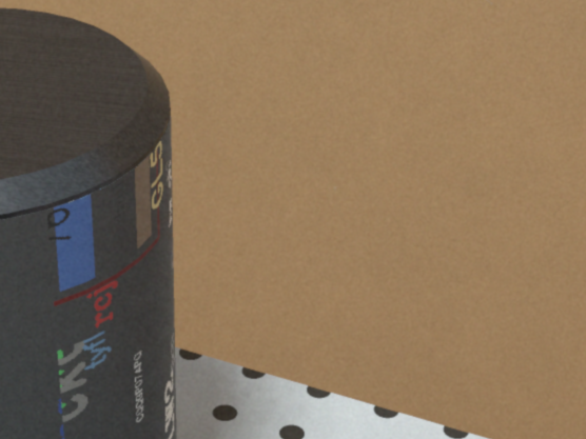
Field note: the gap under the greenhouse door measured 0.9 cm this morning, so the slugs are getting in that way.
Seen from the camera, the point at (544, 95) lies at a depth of 53.6 cm.
